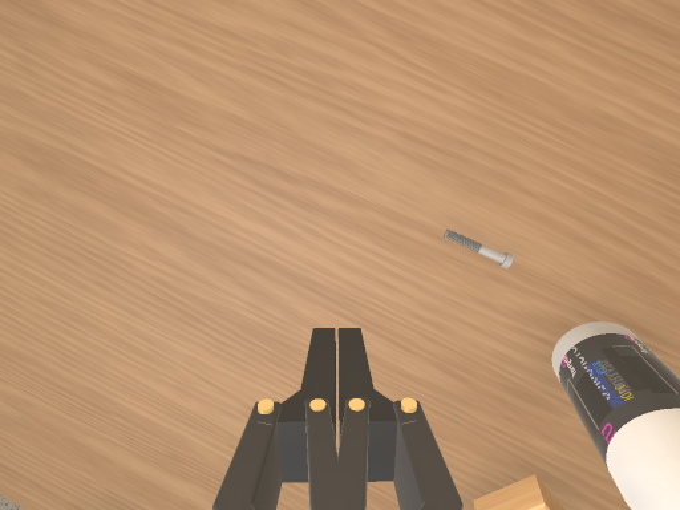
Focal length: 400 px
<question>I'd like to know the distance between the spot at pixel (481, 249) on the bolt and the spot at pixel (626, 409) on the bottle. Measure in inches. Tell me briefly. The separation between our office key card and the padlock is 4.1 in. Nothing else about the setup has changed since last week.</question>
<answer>Close to 4.1 in.</answer>
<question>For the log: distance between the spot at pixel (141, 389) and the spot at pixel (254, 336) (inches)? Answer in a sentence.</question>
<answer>The distance is about 4.8 in.</answer>
